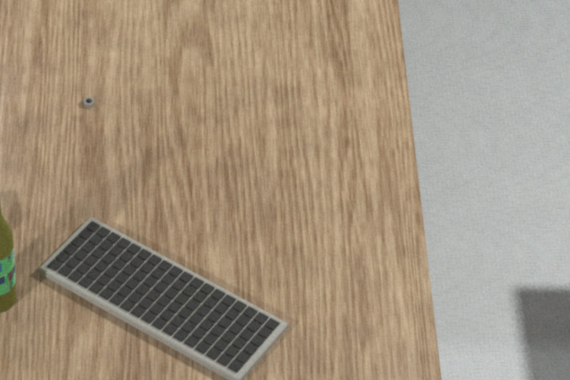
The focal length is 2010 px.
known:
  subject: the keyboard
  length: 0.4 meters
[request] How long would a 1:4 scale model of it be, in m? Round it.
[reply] 0.1 meters
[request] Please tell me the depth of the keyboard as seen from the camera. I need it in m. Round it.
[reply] 3.3 meters
